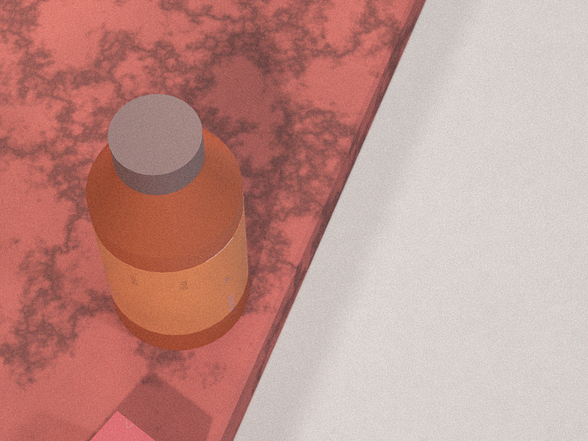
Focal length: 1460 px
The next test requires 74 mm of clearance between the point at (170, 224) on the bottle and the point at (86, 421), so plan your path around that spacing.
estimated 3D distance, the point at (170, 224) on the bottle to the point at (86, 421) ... 103 mm
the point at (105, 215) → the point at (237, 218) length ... 44 mm
